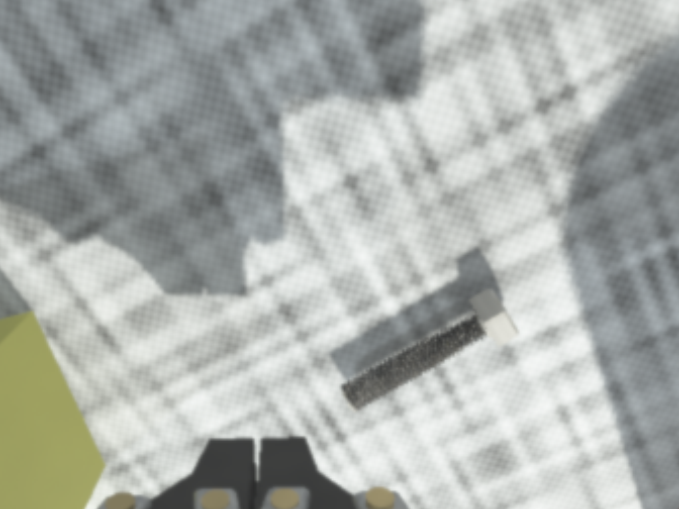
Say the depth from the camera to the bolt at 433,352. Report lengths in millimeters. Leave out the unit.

141

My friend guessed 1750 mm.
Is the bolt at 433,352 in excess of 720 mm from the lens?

no

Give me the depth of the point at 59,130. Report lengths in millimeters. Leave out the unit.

128

